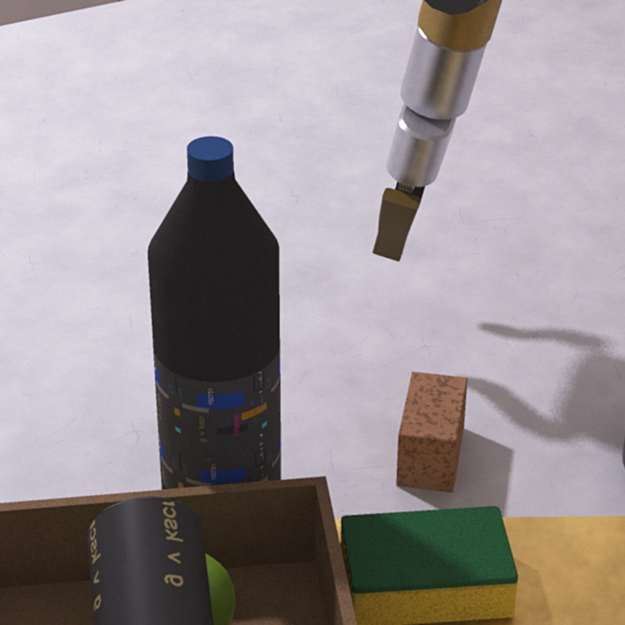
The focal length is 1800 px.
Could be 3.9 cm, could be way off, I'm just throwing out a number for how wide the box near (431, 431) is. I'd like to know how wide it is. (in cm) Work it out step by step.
Depth ≈ 132.7 cm
Endpoints: (400, 427), (462, 435)
Apparent size = √((462 − 400)² + (435 − 427)²) = 63 px
True size = depth × apparent size / focal length = 132.7 × 63 / 1800 = 4.6 cm
